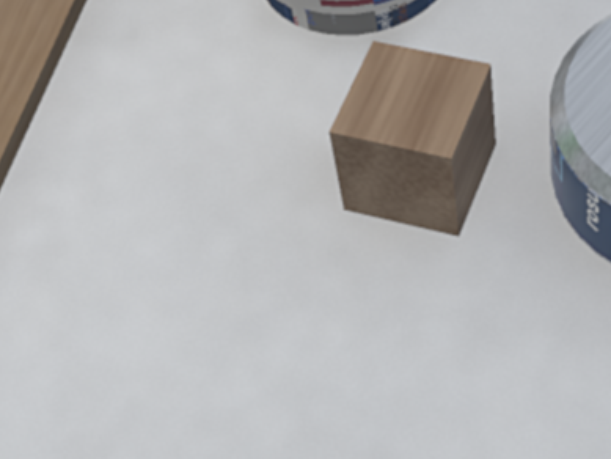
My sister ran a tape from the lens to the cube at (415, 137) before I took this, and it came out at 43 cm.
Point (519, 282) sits 44 cm from the camera.
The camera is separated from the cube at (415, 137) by 43 cm.
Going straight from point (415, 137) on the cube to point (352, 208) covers 4 cm.
